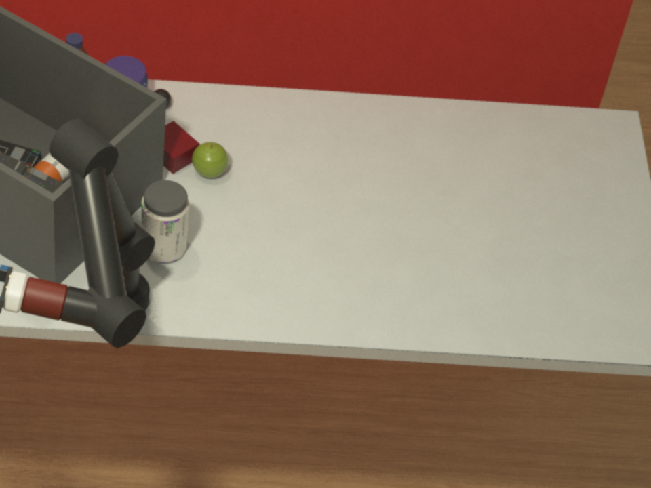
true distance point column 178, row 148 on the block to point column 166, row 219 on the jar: 0.25 m
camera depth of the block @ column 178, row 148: 3.09 m
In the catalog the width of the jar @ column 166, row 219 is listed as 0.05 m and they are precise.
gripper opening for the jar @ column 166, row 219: 0.05 m
